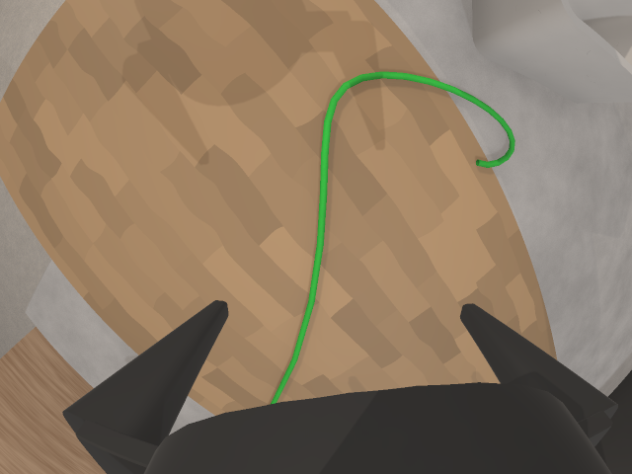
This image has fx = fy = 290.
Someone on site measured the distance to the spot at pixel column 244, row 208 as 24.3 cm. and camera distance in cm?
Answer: 24.3 cm.
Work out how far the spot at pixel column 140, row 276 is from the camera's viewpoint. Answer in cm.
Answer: 25.6 cm from the camera.
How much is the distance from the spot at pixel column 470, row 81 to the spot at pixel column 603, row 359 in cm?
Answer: Straight line: 66.7 cm.
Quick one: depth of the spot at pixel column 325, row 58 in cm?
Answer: It's 20.9 cm away.
